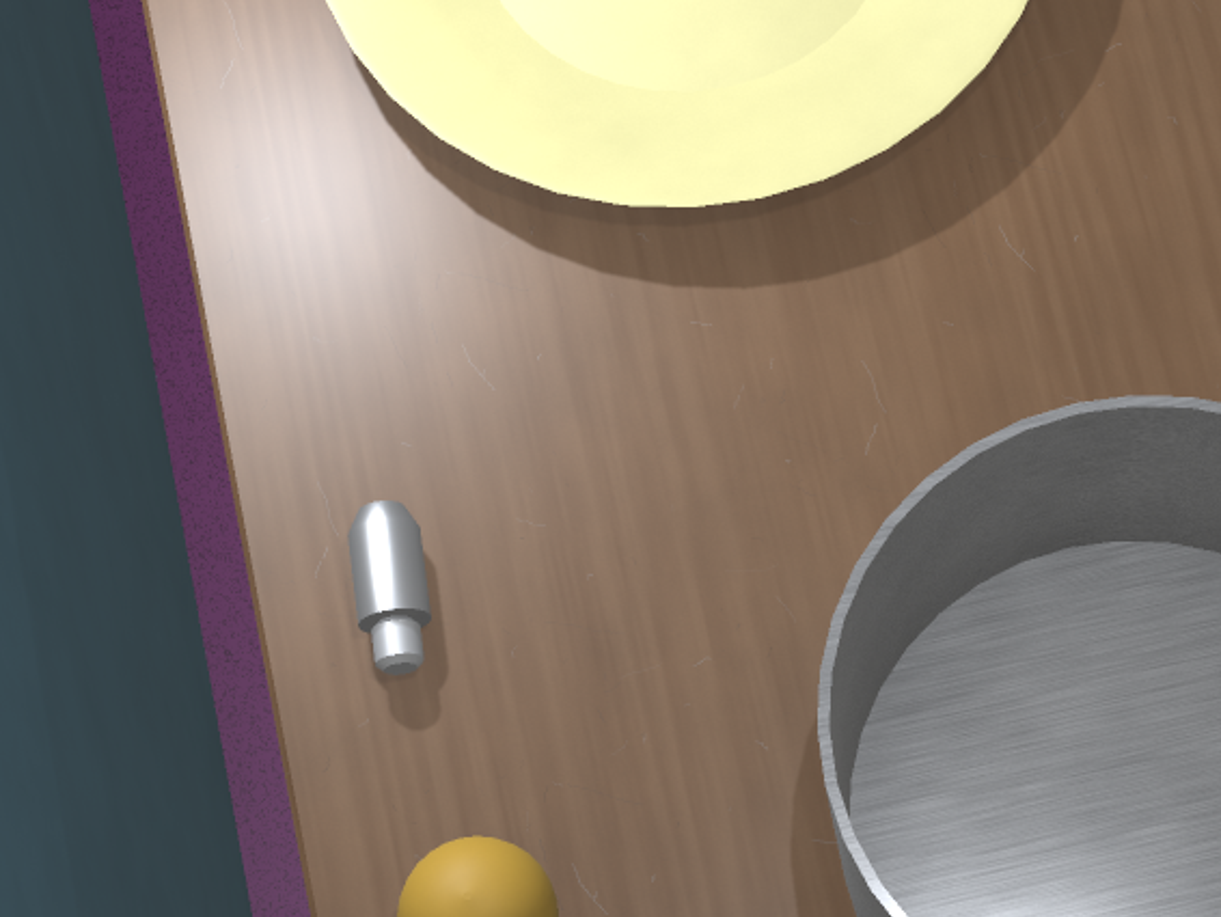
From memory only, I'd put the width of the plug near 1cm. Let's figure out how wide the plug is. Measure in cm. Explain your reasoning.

Distance from the camera ≈ 95.2 cm
Opposite edges: (354, 592), (427, 583)
Apparent size = √((427 - 354)² + (592 - 583)²) = 74 px
Focal length ≈ 3430 px
True size = distance from the camera × apparent size / focal length = 95.2 × 74 / 3430 = 2.1 cm
